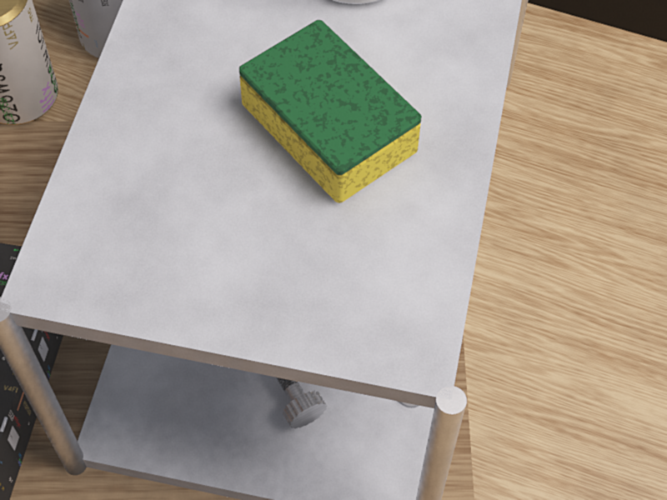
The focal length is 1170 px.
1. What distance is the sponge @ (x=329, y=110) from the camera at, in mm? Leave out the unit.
638
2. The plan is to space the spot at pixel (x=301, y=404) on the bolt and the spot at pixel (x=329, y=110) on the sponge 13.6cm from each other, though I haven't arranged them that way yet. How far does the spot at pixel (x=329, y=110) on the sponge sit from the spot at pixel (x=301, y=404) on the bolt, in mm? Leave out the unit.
234
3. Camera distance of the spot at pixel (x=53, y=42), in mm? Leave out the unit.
1004
